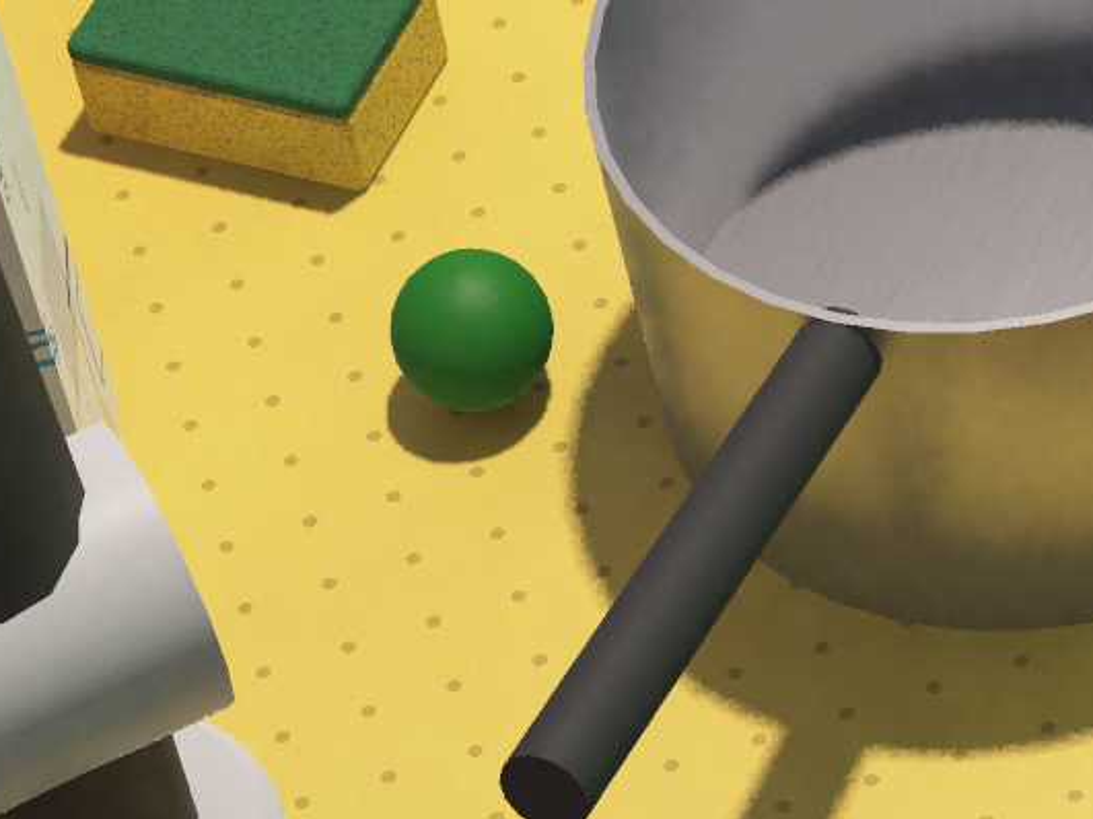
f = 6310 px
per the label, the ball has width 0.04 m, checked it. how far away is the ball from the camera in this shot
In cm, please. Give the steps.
Real span ≈ 4.0 cm (your figure)
Endpoints: (392, 330), (552, 330)
Span in the image = 552 - 392 = 160 px
Distance = focal length × real span / span in the image = 6310 × 4.0 / 160 = 157.8 cm
